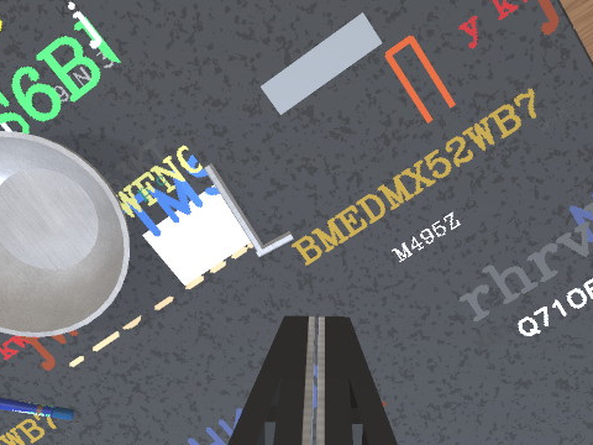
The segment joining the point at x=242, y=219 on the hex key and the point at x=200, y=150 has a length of 4.7 cm.
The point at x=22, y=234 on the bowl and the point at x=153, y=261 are 7.7 cm apart.
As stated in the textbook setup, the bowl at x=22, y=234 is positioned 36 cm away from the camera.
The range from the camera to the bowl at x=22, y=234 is 36 cm.
